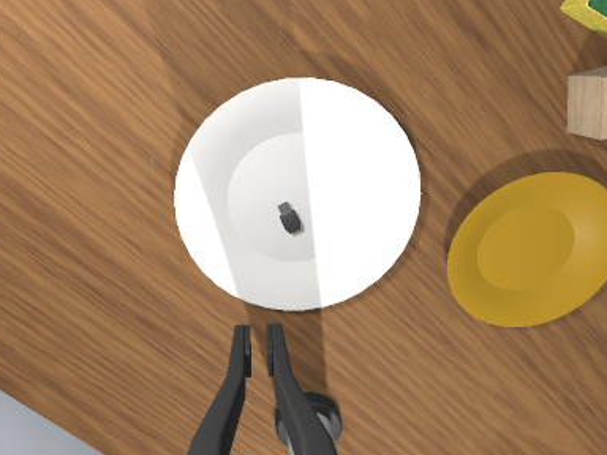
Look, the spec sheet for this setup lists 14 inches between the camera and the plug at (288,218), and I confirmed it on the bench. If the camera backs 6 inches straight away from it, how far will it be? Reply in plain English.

It works out to 20 inches.

